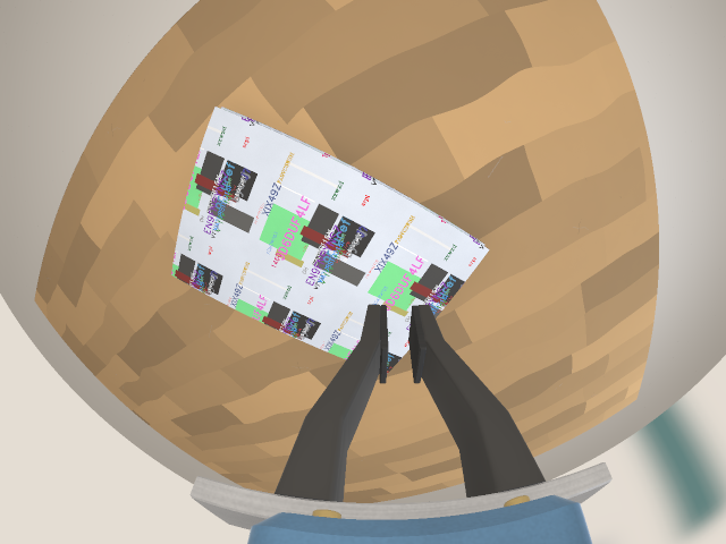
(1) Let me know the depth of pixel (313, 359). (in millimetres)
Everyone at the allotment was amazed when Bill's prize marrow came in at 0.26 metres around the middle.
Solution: The depth at pixel (313, 359) is 284 millimetres.
